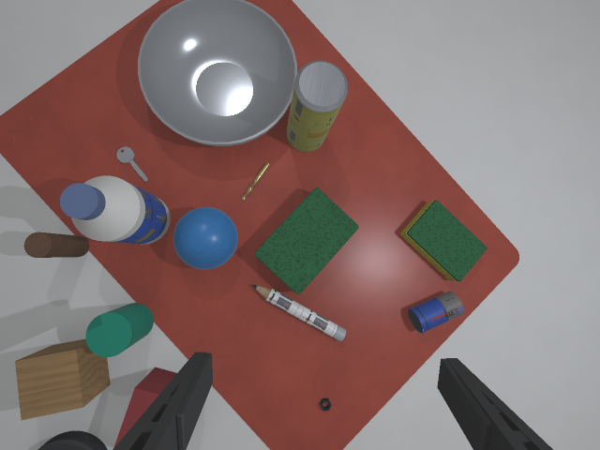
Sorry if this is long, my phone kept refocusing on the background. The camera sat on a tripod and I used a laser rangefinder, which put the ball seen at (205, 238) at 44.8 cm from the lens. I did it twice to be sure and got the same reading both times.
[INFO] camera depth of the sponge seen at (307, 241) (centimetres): 50.5
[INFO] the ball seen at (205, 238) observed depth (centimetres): 44.8
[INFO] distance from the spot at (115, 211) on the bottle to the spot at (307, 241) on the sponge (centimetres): 26.1
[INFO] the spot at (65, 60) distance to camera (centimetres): 54.3
